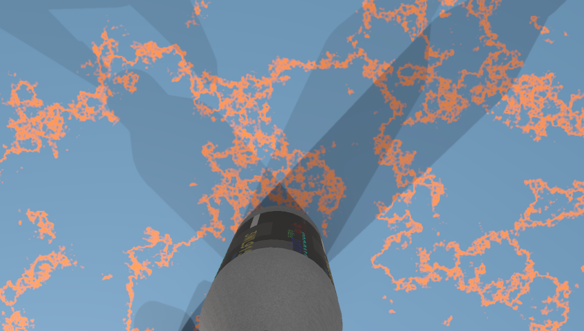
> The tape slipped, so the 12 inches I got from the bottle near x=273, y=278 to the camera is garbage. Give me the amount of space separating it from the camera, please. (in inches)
6 inches, roughly.
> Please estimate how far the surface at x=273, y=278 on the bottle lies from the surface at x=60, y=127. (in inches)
Looks like 7.1 inches.
